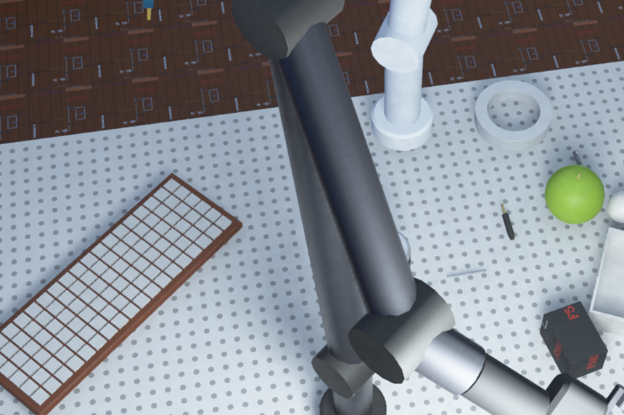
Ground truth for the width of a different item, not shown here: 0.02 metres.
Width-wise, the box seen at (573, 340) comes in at 0.07 metres.
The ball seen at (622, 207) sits 1.73 metres from the camera.
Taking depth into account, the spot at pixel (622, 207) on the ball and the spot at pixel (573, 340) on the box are 0.22 metres apart.
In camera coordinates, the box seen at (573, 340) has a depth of 1.59 metres.
